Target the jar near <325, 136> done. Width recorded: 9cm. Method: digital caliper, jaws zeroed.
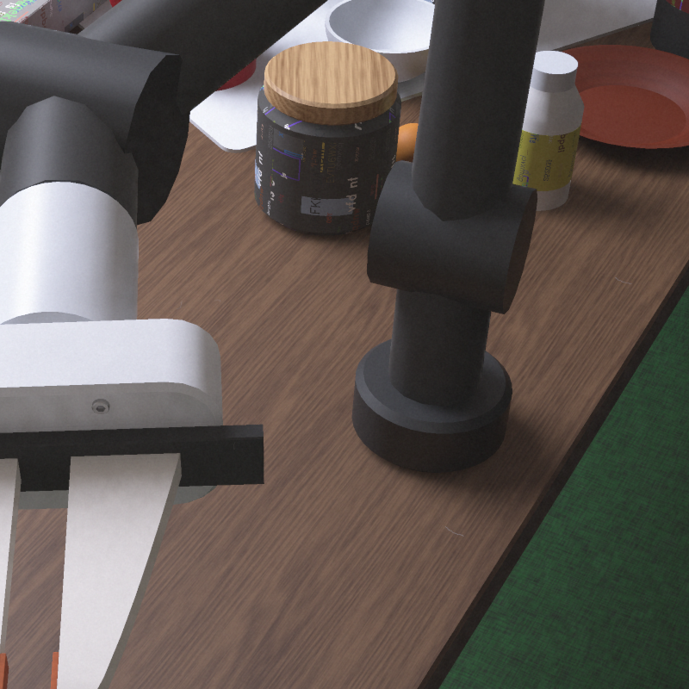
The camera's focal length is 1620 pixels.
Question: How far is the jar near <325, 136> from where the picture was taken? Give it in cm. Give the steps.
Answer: Physical size = 9.0 cm, as given
Endpoints: (257, 135), (397, 141)
Size in pixels = √((397 − 257)² + (141 − 135)²) = 140 px
Depth = focal length × physical size ÷ size in pixels = 1620 × 9.0 ÷ 140 = 104.1 cm
